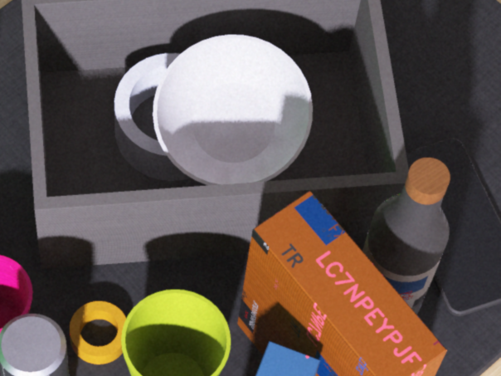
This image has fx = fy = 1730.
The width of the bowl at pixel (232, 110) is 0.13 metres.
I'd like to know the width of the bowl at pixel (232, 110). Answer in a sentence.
The width across the bowl at pixel (232, 110) works out to 0.13 metres.
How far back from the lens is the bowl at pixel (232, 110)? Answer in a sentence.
The camera is separated from the bowl at pixel (232, 110) by 1.46 metres.
